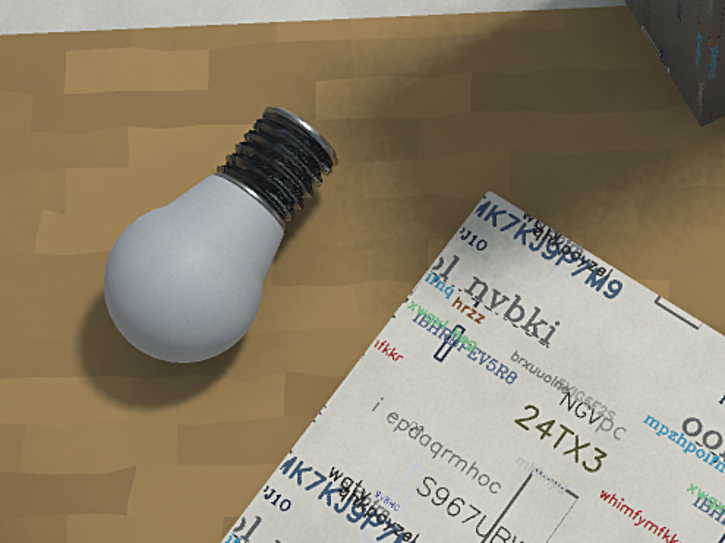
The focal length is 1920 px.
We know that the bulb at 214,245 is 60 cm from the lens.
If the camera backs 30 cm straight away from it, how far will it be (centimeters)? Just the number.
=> 90
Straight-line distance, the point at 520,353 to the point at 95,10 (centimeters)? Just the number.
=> 20.7
